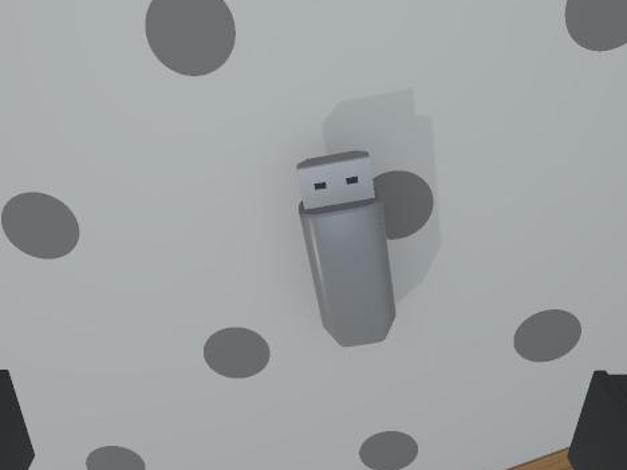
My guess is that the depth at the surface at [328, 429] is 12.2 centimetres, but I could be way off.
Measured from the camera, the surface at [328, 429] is 15.2 centimetres away.
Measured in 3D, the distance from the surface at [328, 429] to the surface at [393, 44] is 10 centimetres.
